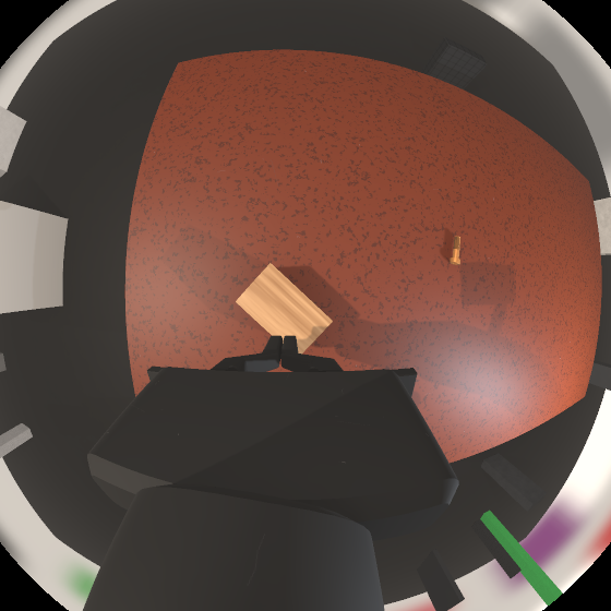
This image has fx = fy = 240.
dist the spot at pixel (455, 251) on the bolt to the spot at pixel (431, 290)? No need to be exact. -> 0.05 metres
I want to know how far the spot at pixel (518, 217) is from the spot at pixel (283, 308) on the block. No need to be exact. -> 0.36 metres
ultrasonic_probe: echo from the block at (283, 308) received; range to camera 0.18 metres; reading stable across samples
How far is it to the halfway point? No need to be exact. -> 0.09 metres
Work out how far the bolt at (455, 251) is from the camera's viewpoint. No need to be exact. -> 0.22 metres
